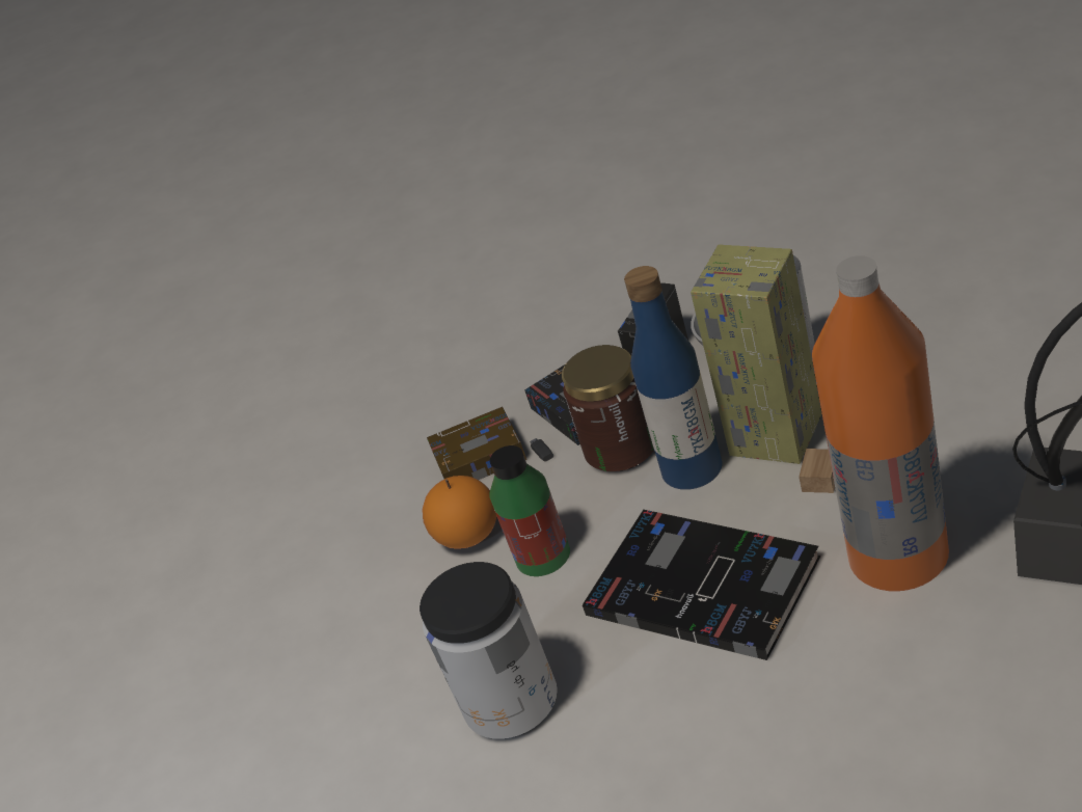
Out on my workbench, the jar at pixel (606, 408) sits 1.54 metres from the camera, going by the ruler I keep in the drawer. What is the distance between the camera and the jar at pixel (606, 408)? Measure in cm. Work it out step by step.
Depth = 154.0 cm (as stated)
So the depth is 154.0 cm.
